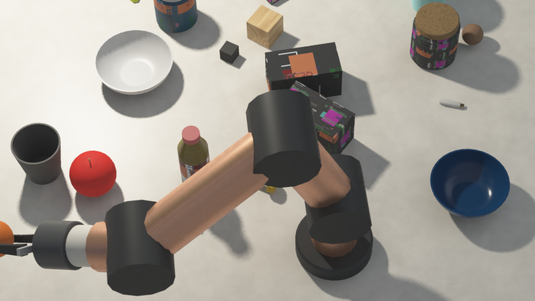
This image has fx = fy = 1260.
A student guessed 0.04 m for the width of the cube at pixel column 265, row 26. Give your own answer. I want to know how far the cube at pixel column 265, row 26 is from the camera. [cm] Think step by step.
Actual size ≈ 6.8 cm
Edge pixels: (249, 18), (280, 34)
Size in the image = sqrt((280 - 249)^2 + (34 - 18)^2) = 35 px
Depth = focal length * actual size / size in the image = 1260 * 6.8 / 35 = 244.8 cm
